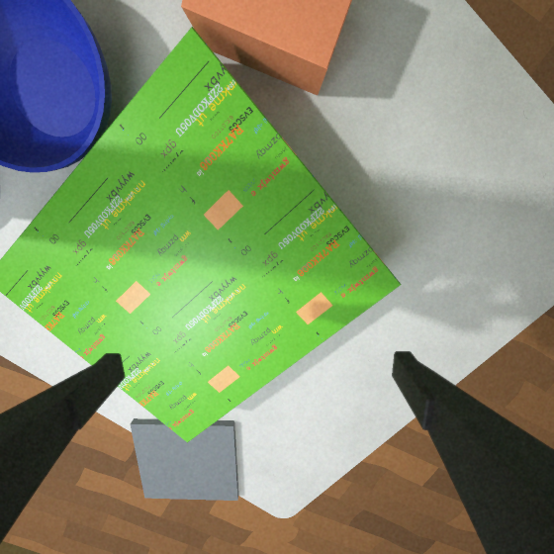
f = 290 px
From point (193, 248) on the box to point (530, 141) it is 24 centimeters.
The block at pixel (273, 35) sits 14 centimeters from the camera.
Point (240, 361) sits 21 centimeters from the camera.
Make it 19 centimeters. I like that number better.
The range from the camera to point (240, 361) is 21 centimeters.
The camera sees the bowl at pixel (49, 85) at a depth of 19 centimeters.
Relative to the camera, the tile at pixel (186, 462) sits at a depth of 29 centimeters.
